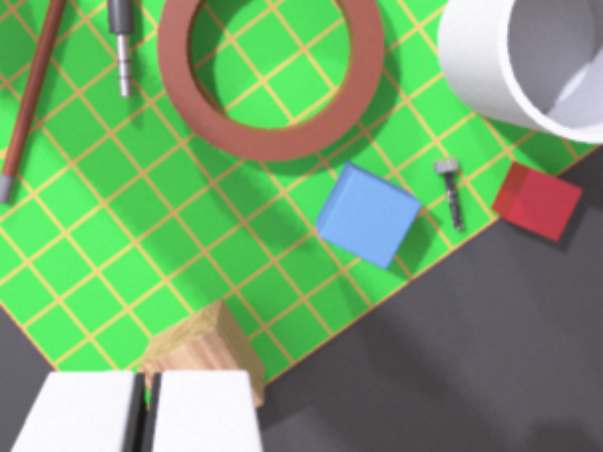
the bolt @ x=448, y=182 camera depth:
14.8 inches.
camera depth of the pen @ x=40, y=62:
14 inches.
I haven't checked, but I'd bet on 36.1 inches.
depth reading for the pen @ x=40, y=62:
14 inches.
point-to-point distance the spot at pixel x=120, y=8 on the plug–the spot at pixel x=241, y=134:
3.2 inches.
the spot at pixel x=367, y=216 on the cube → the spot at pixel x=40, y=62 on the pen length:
6.7 inches.
